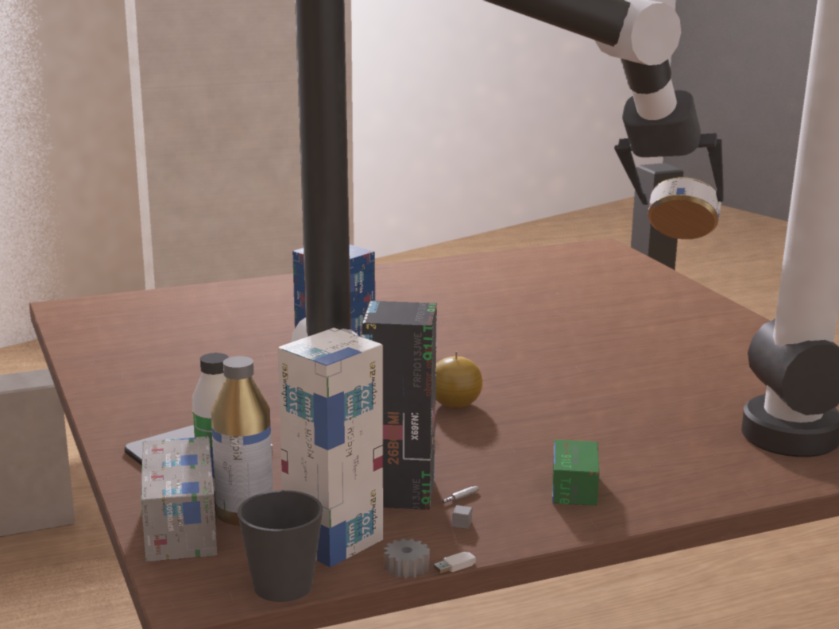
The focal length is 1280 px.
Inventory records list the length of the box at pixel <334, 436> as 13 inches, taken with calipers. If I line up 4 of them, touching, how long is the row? 52 inches.
